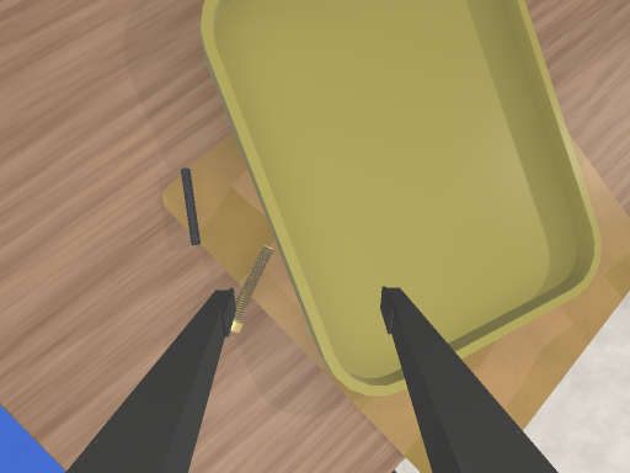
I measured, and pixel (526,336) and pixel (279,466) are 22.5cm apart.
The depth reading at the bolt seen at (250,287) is 24.8cm.
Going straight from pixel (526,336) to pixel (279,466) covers 22.5cm.
